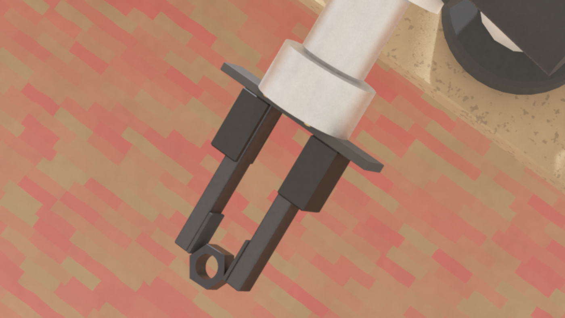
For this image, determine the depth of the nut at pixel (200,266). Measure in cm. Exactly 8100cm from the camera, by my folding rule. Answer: Roughly 106.4cm. The 8100cm figure must have the wrong number or unit.
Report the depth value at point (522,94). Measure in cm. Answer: 138.5cm
